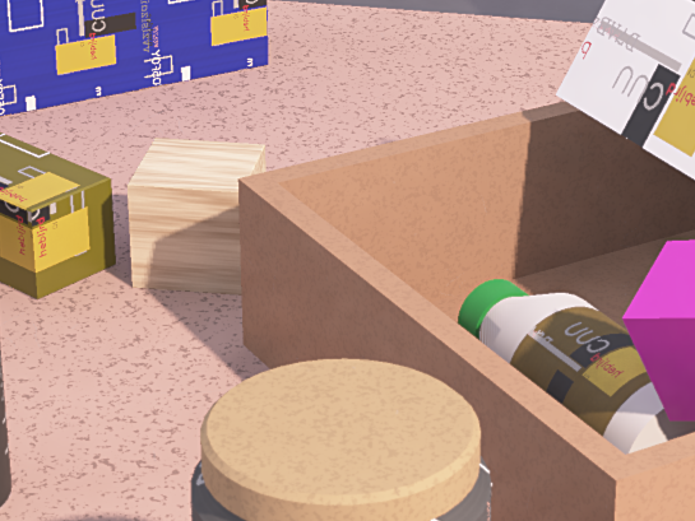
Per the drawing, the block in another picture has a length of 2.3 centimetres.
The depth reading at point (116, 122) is 120.1 centimetres.
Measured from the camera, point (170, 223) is 102.6 centimetres away.
